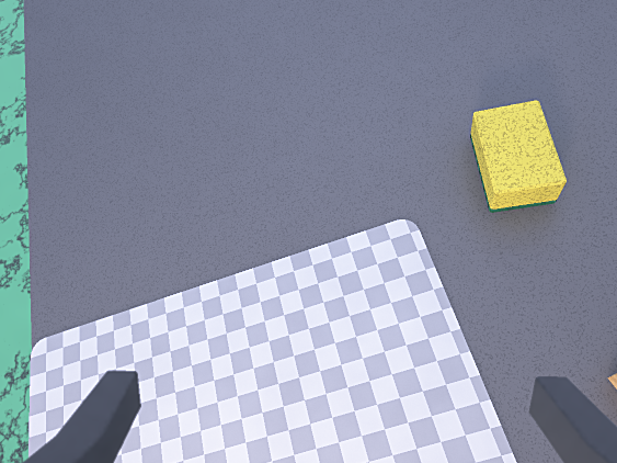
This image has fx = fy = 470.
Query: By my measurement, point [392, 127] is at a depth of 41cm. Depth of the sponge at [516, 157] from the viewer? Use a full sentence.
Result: The distance from the camera to the sponge at [516, 157] is 33.9cm.
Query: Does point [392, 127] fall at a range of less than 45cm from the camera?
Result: Yes.
